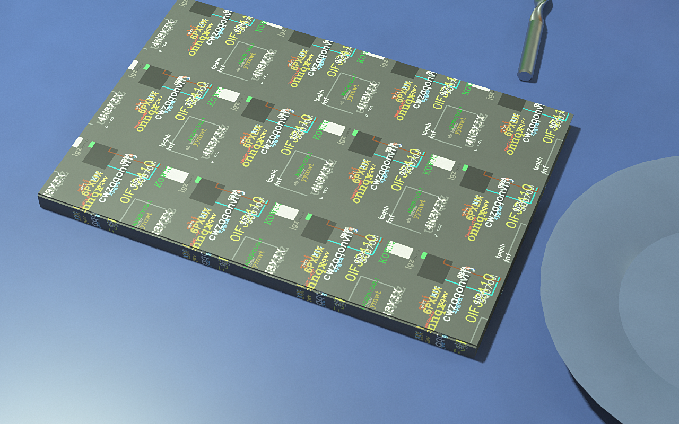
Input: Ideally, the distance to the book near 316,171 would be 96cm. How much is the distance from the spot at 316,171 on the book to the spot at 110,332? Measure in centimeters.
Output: approximately 13.3cm
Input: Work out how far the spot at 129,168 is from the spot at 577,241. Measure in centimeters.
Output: approximately 22.8cm
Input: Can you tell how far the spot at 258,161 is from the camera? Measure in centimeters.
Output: approximately 69.5cm
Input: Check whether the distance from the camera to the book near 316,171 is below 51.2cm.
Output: no
